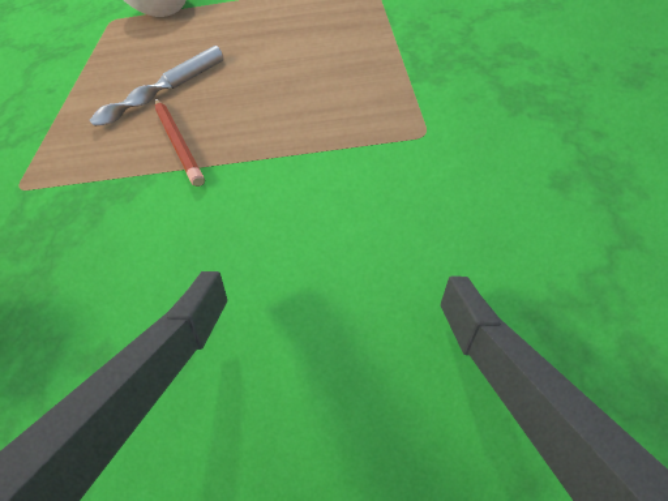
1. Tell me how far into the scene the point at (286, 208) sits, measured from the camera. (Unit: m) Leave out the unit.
0.161
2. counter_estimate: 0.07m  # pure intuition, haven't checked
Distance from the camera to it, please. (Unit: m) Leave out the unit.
0.161
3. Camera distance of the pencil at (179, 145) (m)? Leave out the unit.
0.181
